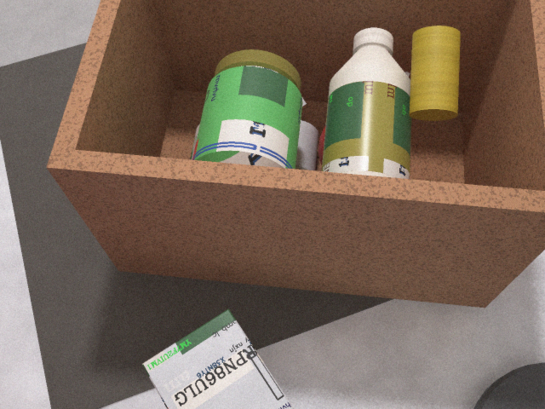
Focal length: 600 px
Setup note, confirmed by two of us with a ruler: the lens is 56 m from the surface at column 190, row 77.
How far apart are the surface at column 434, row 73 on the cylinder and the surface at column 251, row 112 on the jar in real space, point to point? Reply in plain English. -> Just about 12.5 cm.
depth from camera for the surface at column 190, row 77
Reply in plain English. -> 56 m can't be right. It looks like about 55.7 cm.
